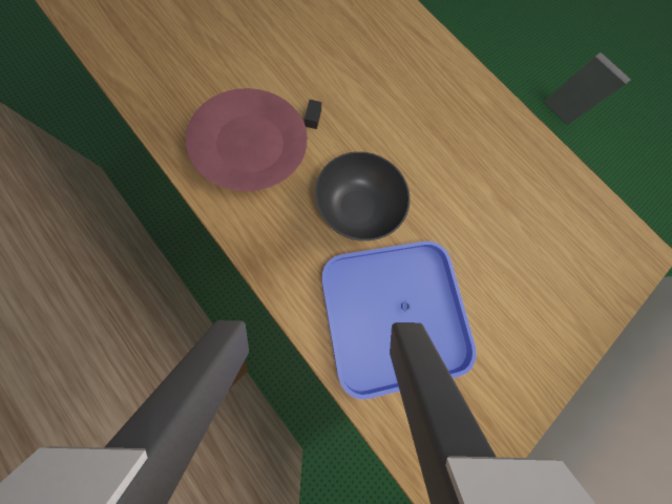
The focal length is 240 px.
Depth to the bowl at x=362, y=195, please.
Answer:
Roughly 41.3 cm.
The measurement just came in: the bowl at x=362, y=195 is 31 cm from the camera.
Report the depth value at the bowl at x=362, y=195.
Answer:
31 cm.
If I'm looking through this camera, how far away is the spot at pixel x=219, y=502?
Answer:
Roughly 32.3 cm.
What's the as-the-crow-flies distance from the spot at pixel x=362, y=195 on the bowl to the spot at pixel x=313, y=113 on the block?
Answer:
Roughly 13 cm.
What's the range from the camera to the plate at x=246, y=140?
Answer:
Roughly 31.1 cm.
